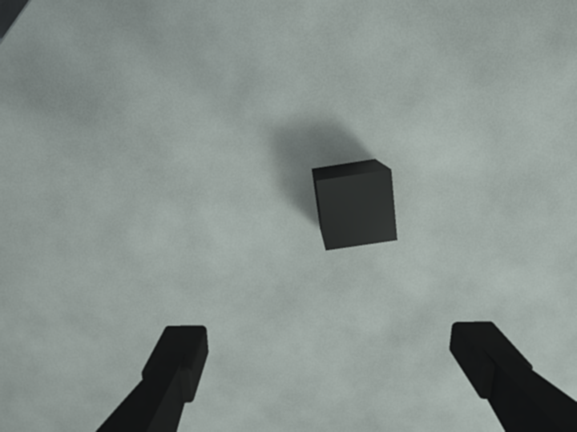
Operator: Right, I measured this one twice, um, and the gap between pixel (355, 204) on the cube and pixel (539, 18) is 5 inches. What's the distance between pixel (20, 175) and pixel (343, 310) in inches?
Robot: ~8 inches
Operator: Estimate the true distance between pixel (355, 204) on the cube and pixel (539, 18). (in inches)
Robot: 5 inches
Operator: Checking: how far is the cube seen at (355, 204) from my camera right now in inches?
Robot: ~7 inches
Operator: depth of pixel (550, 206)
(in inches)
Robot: ~9 inches
